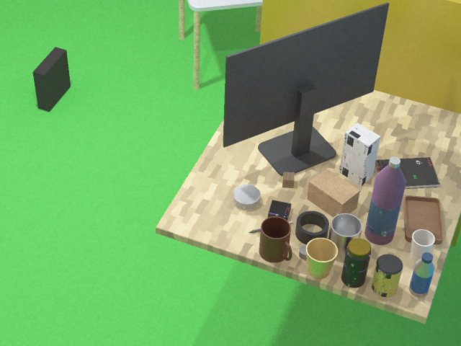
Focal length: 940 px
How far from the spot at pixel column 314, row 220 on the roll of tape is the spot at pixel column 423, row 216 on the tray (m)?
Roughly 0.34m.
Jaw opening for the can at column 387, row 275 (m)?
I'd say 0.07m.
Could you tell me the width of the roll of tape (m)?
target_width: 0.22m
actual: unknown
0.1m, roughly.
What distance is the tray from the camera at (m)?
Roughly 2.9m from the viewpoint.
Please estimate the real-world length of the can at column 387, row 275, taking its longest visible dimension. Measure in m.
Maybe 0.12m.
